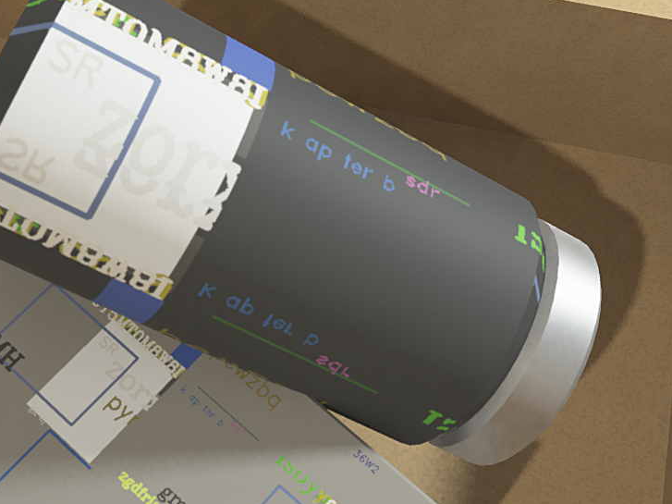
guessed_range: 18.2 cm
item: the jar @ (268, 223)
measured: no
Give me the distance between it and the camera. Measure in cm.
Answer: The camera sees the jar @ (268, 223) at a depth of 21.5 cm.
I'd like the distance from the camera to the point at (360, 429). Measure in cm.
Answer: The point at (360, 429) sits 31.8 cm from the camera.
